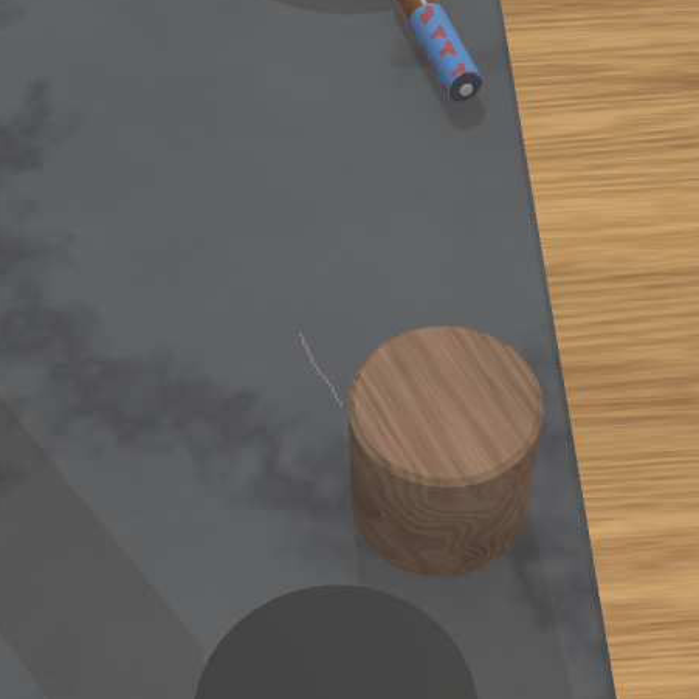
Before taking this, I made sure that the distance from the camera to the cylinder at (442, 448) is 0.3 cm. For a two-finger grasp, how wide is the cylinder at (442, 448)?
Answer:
0.038 m
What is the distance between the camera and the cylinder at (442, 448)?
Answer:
Roughly 0.303 m. The 0.3 cm figure must have the wrong number or unit.
